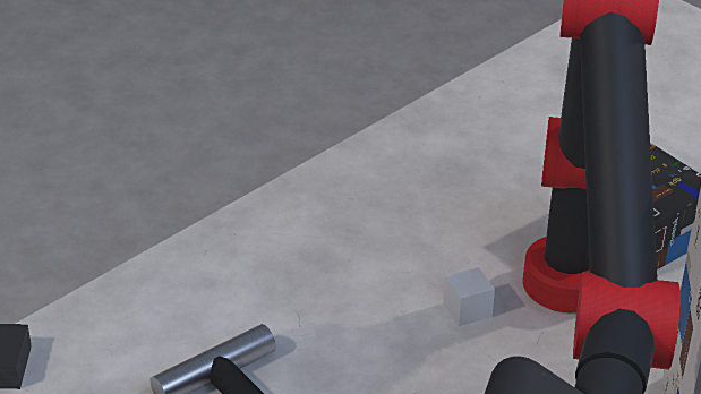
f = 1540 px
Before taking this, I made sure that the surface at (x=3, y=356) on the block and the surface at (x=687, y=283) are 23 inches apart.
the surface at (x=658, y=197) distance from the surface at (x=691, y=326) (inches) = 10
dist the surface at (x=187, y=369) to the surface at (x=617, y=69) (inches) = 18
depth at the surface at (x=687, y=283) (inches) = 49
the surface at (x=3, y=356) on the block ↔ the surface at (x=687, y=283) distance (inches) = 23
